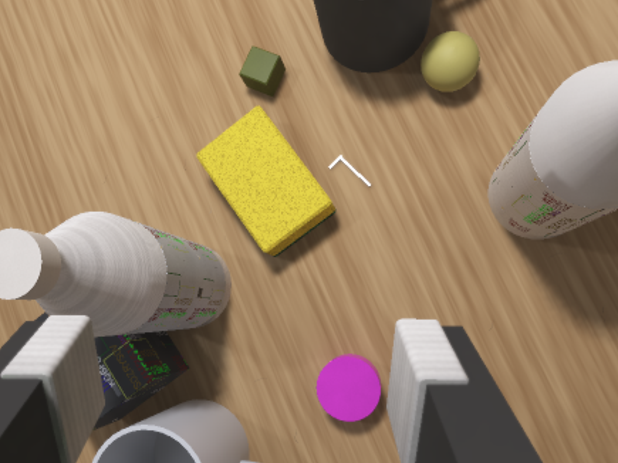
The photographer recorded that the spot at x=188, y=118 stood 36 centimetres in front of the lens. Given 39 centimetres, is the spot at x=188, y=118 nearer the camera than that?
yes

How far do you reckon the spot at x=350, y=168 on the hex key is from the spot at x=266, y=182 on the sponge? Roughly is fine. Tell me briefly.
I get 6 centimetres.

